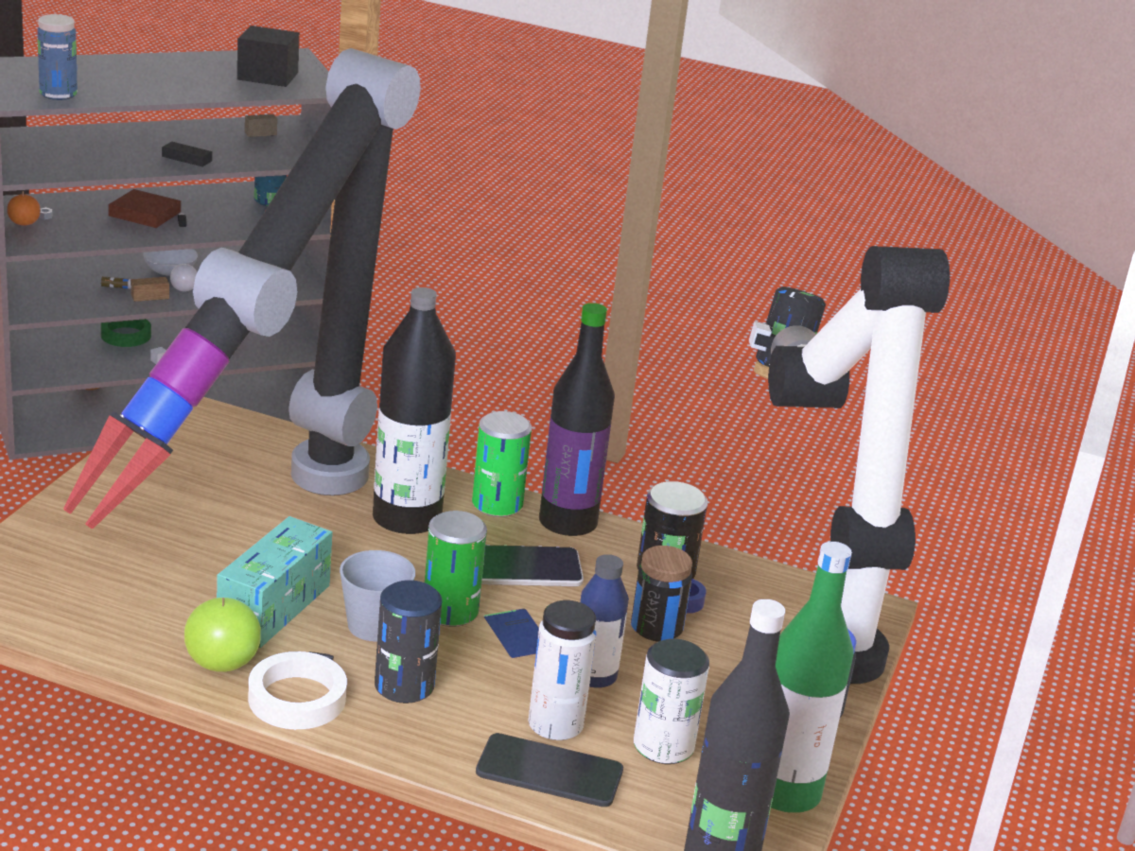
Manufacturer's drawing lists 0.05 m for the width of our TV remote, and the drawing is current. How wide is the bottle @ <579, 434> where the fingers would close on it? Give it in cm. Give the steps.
Depth: about 228.6 cm
Edges: (550, 415), (610, 423)
Apparent span = sqrt((610 - 550)^2 + (423 - 415)^2) = 61 px
Focal length: about 1860 px
True span = depth * apparent span / focal length = 228.6 * 61 / 1860 = 7.5 cm
